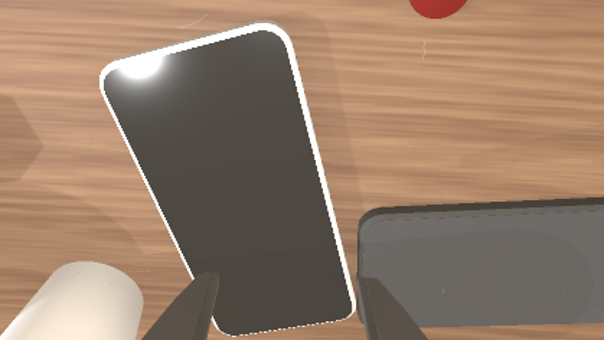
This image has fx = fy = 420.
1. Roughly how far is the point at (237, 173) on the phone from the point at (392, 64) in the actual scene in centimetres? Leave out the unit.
7.2
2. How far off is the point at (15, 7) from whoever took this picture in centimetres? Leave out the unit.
13.7
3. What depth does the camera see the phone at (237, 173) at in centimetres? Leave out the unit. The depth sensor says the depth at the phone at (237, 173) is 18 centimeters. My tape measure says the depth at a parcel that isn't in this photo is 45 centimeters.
18
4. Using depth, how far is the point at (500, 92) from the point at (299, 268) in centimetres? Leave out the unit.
11.9
